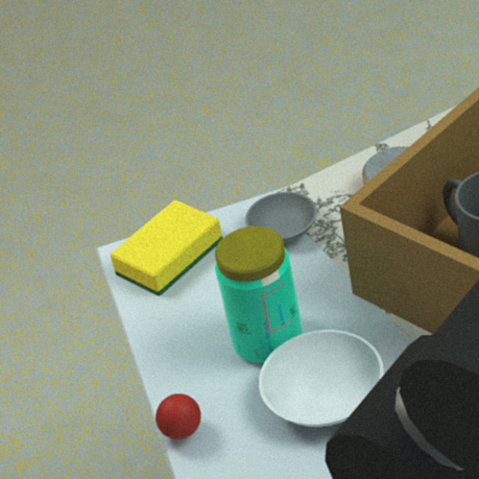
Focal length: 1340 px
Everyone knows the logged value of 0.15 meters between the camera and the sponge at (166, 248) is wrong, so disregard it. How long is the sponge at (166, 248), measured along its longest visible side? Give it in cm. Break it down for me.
Distance from the camera ≈ 146.2 cm
Opposite edges: (128, 281), (205, 213)
Size in pixels = √((205 - 128)² + (281 - 213)²) = 103 px
True size = distance from the camera · size in pixels / focal length = 146.2 · 103 / 1340 = 11.2 cm
